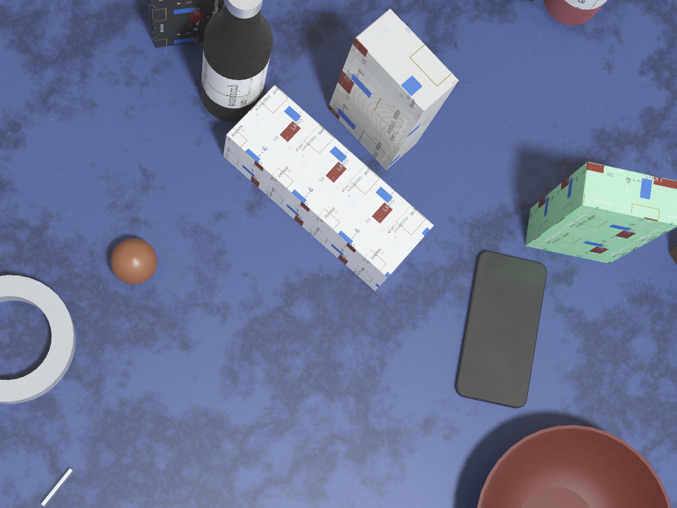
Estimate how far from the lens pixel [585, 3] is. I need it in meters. 1.137m
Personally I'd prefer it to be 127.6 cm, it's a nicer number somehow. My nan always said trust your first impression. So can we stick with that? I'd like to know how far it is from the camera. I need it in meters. 1.137m
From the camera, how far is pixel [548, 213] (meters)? 1.07m
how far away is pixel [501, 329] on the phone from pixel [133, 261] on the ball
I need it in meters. 0.357m
